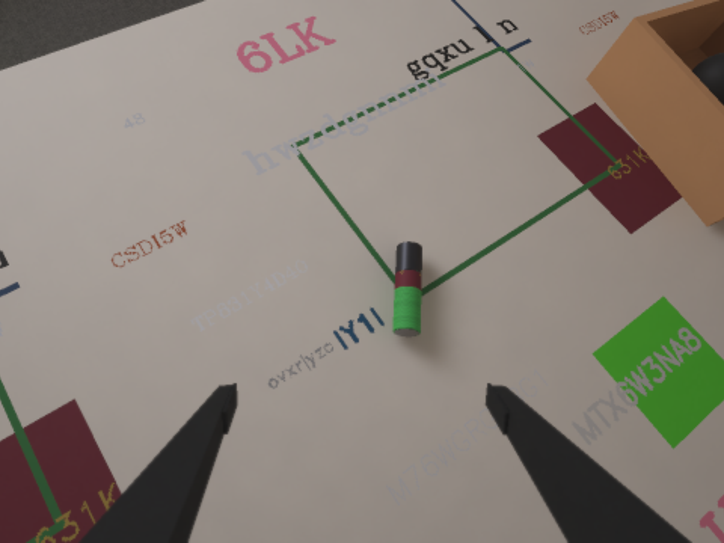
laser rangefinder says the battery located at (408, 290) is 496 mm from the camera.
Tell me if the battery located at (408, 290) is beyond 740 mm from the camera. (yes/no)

No

